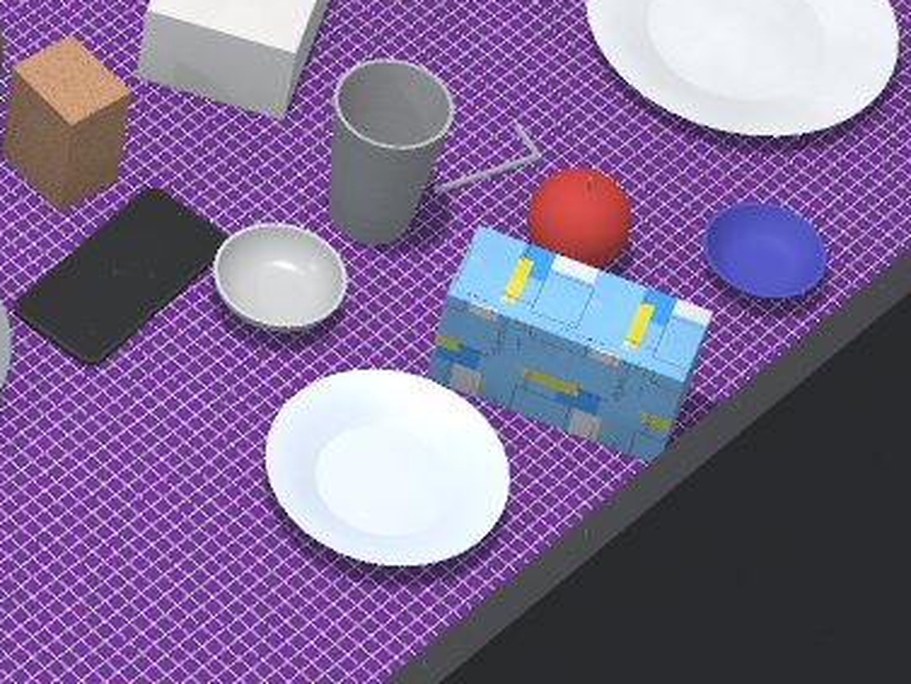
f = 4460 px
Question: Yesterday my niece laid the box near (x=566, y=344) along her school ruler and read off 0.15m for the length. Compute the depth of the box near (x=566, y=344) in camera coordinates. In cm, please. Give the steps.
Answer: Real size = 15.0 cm (from the question)
Endpoints: (445, 298), (687, 389)
Apparent size = sqrt((687 - 445)**2 + (389 - 298)**2) = 259 px
Depth = focal length * real size / apparent size = 4460 * 15.0 / 259 = 258.3 cm
